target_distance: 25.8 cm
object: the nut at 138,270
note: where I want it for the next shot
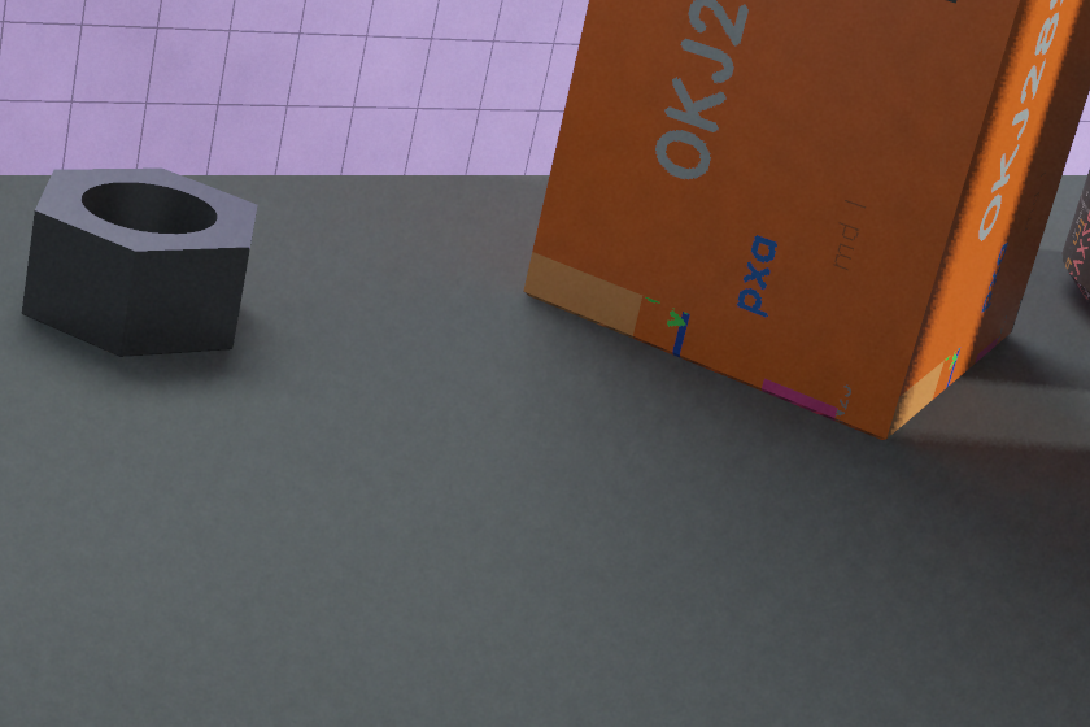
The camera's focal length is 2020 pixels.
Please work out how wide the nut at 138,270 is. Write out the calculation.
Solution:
Depth ~ 30.0 cm
Endpoints: (30, 244), (244, 279)
Size in the image = sqrt((244 - 30)**2 + (279 - 244)**2) = 217 px
True size = depth * size in the image / focal length = 30.0 * 217 / 2020 = 3.2 cm
